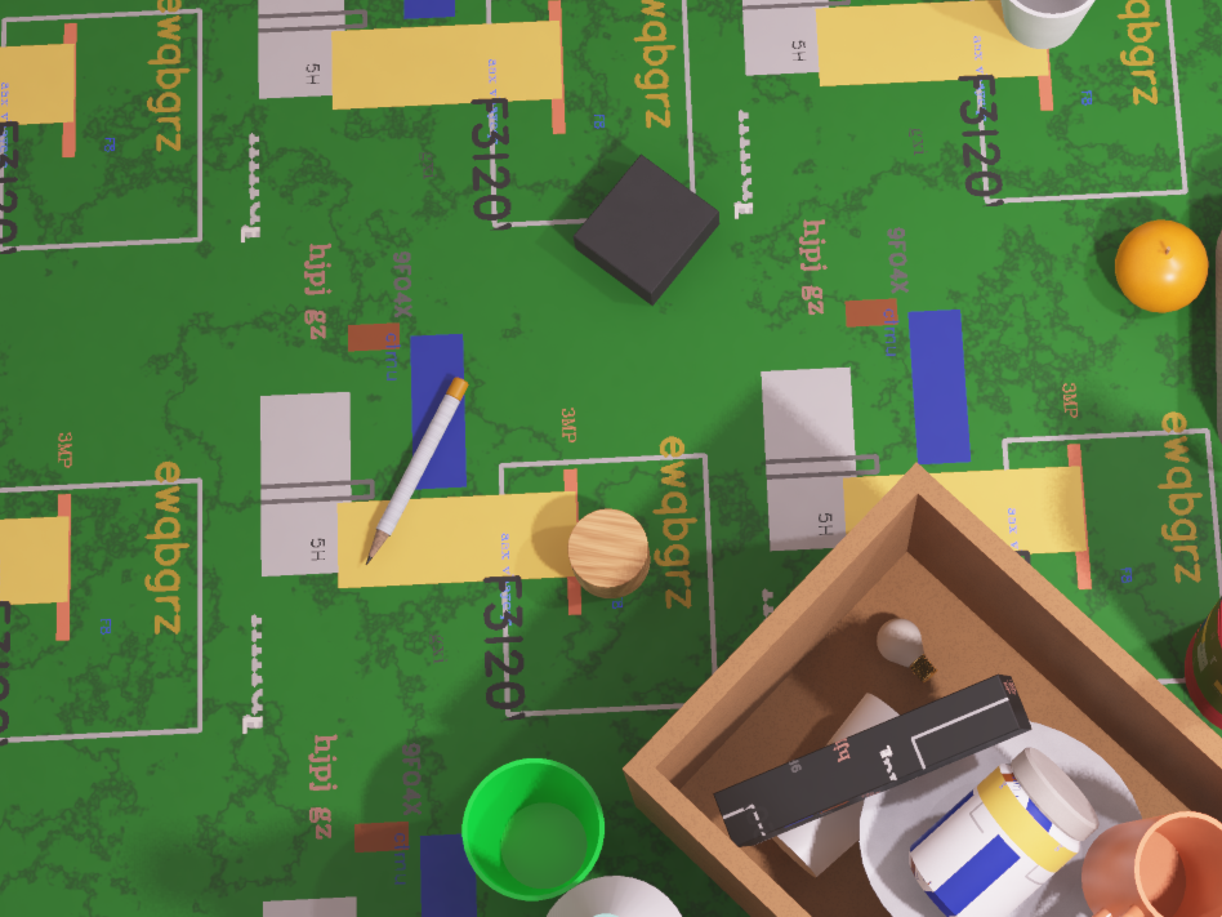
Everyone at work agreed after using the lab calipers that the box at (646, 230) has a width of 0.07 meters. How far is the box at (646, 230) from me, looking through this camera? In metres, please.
~1.94 meters

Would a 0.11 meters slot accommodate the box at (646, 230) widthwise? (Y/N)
Y

